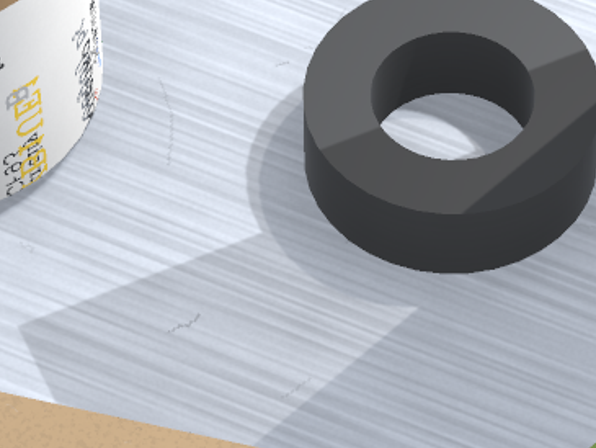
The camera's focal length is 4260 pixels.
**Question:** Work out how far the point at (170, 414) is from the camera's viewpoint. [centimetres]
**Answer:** Roughly 80.5 cm.

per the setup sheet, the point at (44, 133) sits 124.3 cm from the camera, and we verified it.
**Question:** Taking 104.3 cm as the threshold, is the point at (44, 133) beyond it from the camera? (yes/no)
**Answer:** Yes

